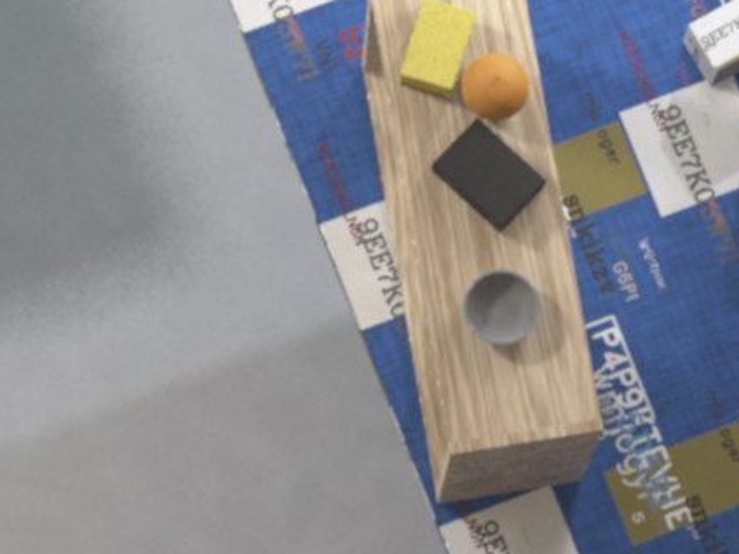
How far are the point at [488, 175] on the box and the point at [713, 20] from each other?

Roughly 0.47 m

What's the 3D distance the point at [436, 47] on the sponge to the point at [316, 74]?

Roughly 0.39 m

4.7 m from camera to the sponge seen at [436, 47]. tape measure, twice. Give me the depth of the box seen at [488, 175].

Roughly 4.68 m

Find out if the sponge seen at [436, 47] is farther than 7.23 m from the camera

Nope

